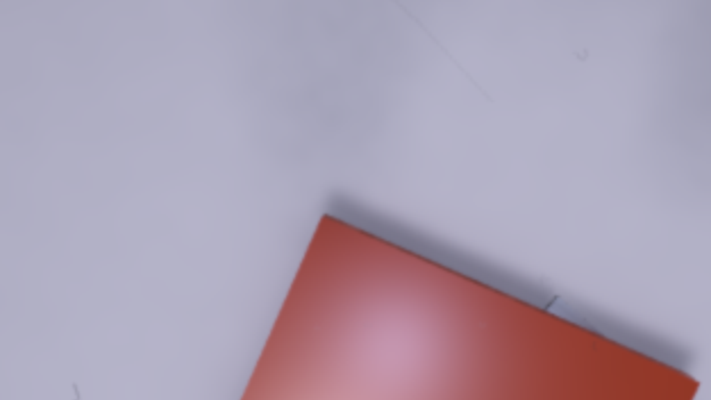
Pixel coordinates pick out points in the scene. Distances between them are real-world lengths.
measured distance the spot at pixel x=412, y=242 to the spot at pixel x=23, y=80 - 0.1 meters
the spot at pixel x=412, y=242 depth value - 0.204 meters
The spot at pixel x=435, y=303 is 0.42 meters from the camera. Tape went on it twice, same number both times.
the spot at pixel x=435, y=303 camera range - 0.42 meters
